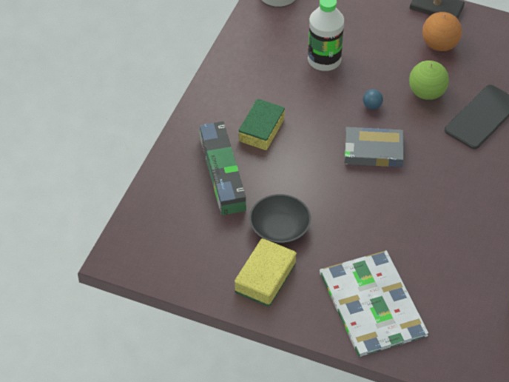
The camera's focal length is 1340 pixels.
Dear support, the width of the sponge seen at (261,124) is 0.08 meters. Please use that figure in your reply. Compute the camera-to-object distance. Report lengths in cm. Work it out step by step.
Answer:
Real size ≈ 8.0 cm (given)
Opposite edges: (247, 116), (276, 132)
Size in pixels = √((276 − 247)² + (132 − 116)²) = 33 px
Depth = focal length × real size ÷ size in pixels = 1340 × 8.0 ÷ 33 = 324.8 cm
